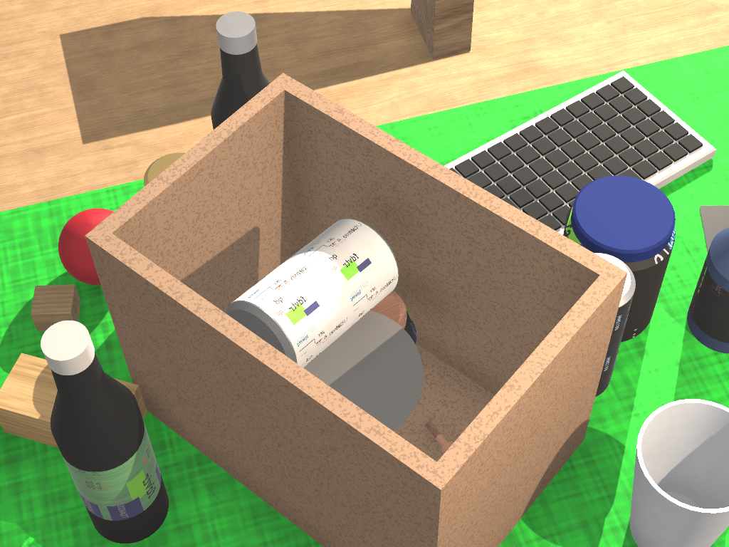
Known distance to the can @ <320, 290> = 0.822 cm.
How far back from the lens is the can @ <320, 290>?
About 0.822 meters, going by the photo. Is 0.822 cm a typo?

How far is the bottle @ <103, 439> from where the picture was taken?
The depth is 0.793 meters.

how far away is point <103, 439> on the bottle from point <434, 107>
It comes to 1.733 meters.

